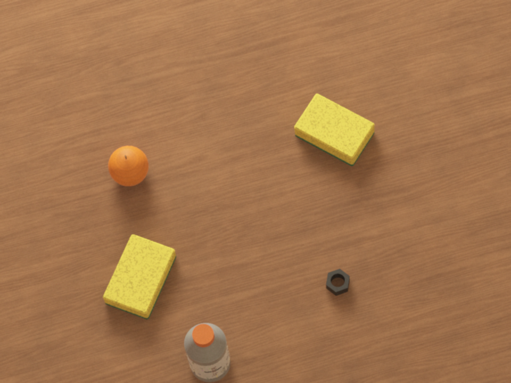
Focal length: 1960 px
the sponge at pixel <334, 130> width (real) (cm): 7
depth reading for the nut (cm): 286
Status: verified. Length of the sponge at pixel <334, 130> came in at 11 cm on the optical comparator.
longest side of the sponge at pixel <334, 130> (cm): 11
